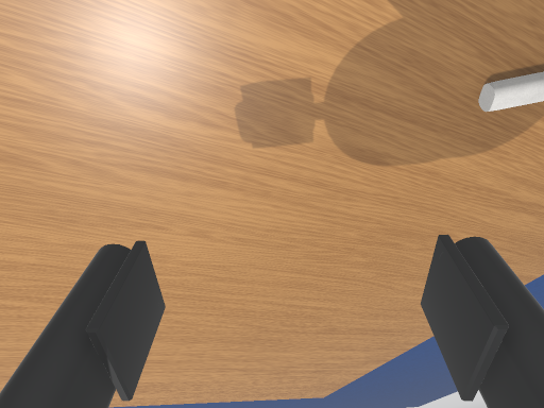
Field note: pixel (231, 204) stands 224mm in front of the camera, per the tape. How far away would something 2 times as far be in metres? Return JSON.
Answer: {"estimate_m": 0.448}
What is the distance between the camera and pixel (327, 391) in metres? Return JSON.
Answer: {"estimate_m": 0.648}
